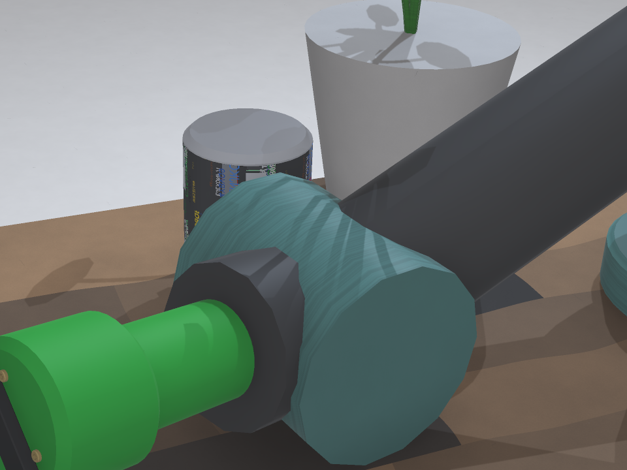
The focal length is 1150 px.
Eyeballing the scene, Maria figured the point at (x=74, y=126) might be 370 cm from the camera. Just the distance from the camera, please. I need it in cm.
approximately 284.2 cm

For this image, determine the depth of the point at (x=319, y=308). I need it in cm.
approximately 52 cm

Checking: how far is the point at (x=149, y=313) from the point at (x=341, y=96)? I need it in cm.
approximately 18.3 cm

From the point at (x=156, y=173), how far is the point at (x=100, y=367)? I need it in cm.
approximately 220.1 cm

